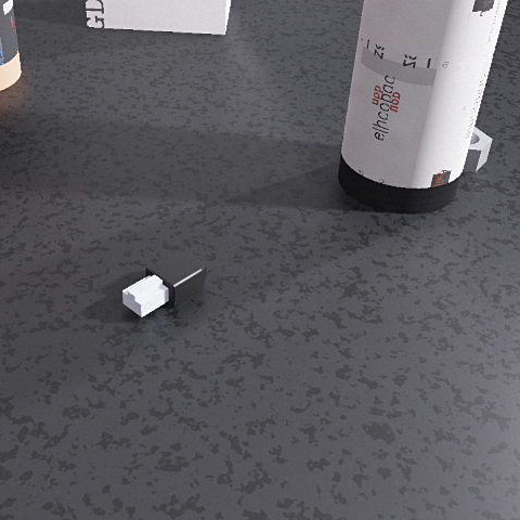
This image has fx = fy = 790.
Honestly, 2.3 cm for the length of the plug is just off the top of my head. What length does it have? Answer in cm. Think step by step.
Distance from the camera ≈ 32.4 cm
Edges: (127, 306), (203, 262)
Size in pixels = √((203 - 127)² + (306 - 262)²) = 88 px
Actual size = distance from the camera × size in pixels / focal length = 32.4 × 88 / 790 = 3.6 cm
